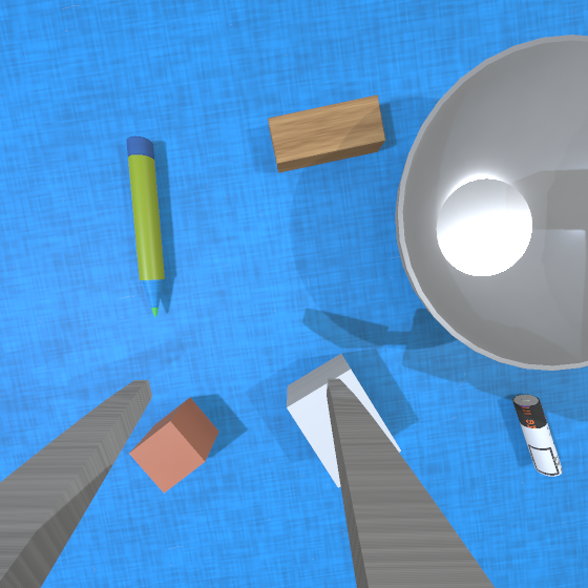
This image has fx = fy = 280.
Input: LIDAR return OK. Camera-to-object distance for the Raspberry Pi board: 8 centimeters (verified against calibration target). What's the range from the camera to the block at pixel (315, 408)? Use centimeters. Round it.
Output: 20 centimeters
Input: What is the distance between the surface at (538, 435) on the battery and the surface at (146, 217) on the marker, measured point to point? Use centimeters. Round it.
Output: 36 centimeters
